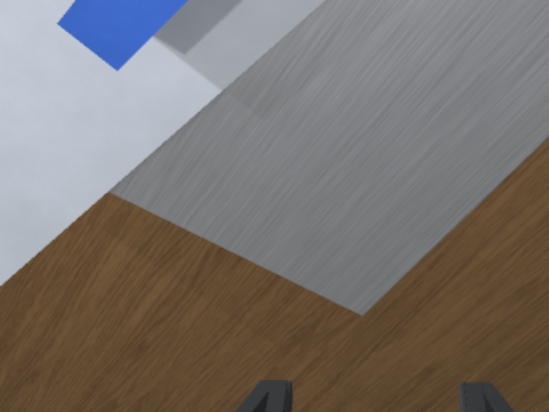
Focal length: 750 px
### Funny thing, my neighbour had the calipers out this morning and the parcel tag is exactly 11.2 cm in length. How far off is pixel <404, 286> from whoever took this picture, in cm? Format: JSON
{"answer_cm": 158.7}

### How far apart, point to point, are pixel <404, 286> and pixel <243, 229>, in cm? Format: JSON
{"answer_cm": 112.7}

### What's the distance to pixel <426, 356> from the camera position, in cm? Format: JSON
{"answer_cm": 172.7}

